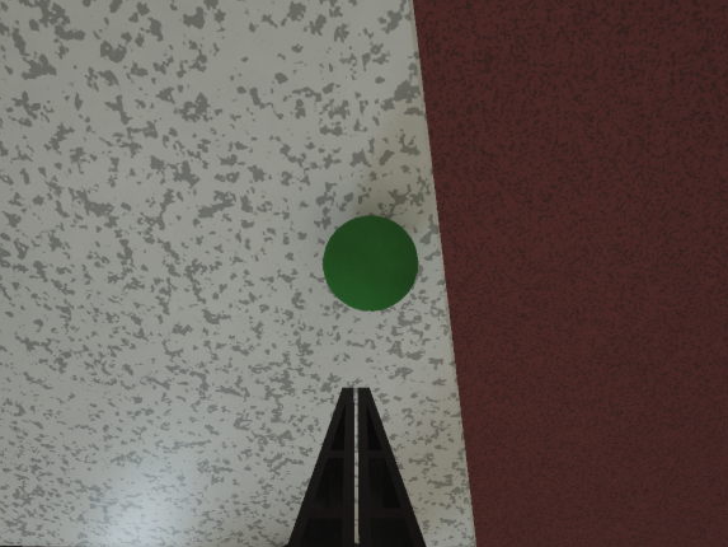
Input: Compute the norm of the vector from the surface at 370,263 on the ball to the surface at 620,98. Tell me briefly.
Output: My estimate is 95.5 centimetres.
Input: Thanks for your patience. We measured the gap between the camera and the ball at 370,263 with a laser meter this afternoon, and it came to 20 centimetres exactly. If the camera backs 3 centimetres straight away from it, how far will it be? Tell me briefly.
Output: That would be 23 centimetres.
